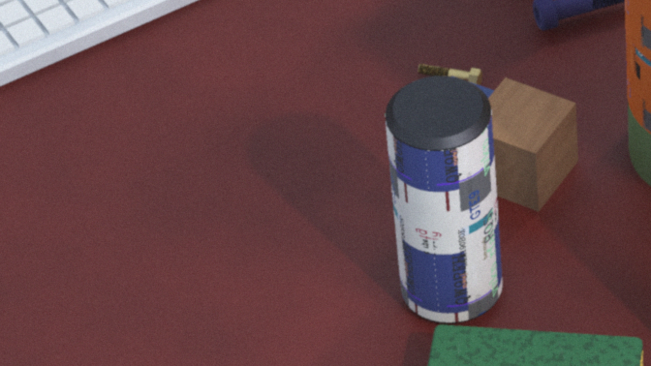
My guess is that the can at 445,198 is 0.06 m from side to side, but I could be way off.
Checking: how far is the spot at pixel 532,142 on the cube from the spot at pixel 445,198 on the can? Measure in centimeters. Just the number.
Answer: 11
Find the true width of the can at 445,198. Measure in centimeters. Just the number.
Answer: 5
